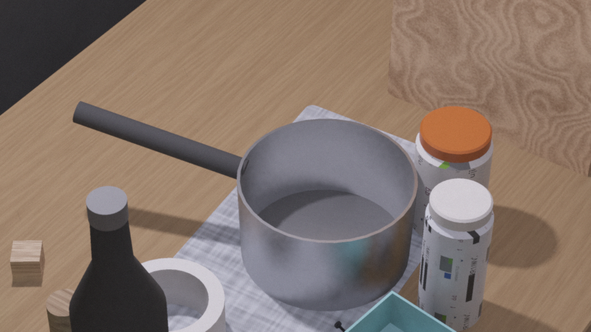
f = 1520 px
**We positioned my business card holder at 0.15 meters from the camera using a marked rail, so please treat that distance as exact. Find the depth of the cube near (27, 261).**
1.44 meters

